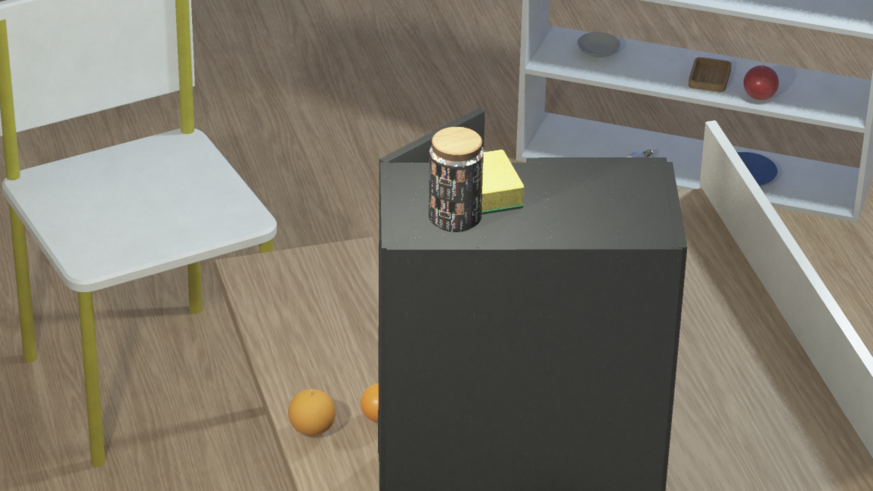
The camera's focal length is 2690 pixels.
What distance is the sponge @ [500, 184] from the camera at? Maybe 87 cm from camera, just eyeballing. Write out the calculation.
Real size ≈ 5.6 cm
Edge pixels: (483, 182), (521, 182)
Size in pixels = 521 - 483 = 38 px
Distance = focal length × real size / size in pixels = 2690 × 5.6 / 38 = 396.4 cm
